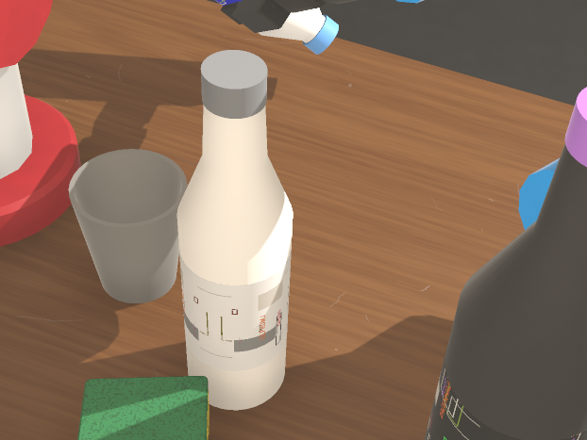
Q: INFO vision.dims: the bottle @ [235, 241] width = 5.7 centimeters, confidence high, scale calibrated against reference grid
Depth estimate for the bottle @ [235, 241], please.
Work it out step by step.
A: Real span = 5.7 cm (as stated)
Opposite edges: (178, 229), (292, 229)
Span in pixels = 292 - 178 = 114 px
Focal length ≈ 950 px
Distance from the camera = focal length * real span / span in pixels = 950 * 5.7 / 114 = 47.5 cm
